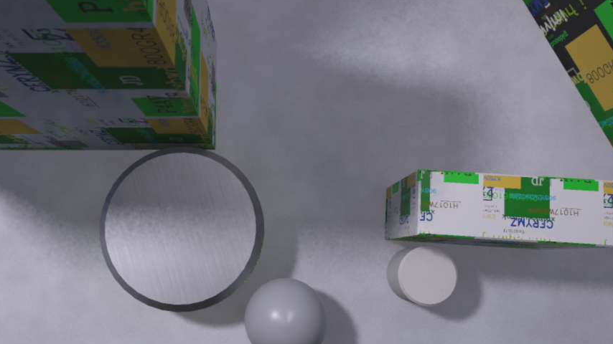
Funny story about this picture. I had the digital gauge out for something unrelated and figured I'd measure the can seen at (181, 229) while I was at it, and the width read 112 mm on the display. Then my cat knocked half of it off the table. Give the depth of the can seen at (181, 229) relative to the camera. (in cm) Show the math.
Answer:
Real span ≈ 11.2 cm (your figure)
Endpoints: (100, 229), (263, 229)
Apparent span = 263 - 100 = 163 px
Focal length ≈ 570 px
Depth = focal length × real span / apparent span = 570 × 11.2 / 163 = 39.2 cm
